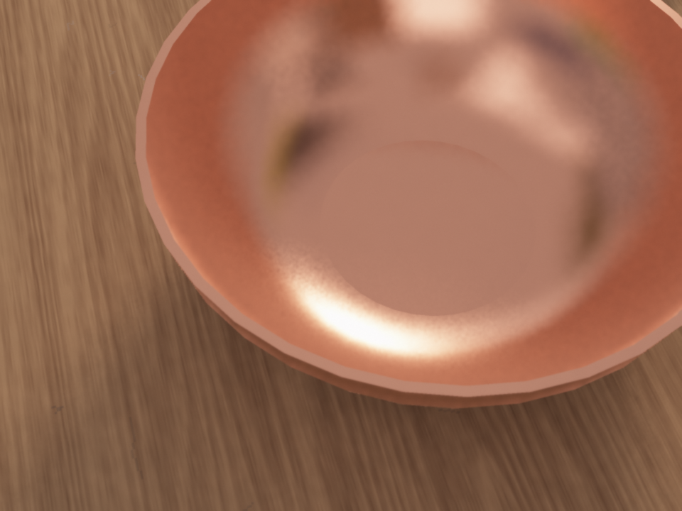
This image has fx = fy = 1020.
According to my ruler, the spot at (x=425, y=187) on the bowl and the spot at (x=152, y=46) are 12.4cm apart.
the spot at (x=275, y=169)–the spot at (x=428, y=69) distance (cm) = 7
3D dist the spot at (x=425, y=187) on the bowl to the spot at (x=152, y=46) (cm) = 12.4
